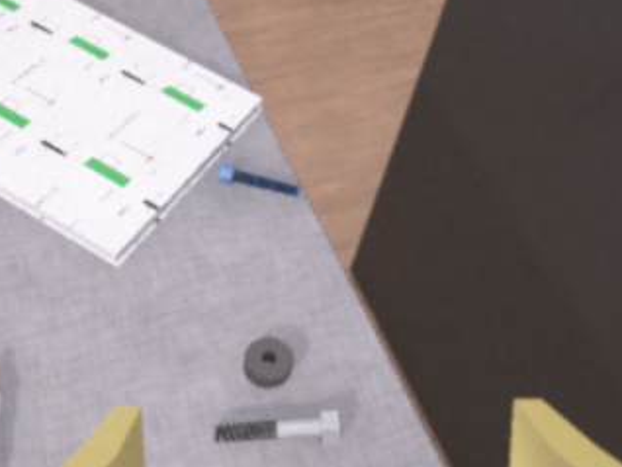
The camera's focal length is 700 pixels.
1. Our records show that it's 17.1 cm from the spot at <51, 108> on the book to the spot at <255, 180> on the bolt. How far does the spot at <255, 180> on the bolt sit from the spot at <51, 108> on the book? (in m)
0.171 metres
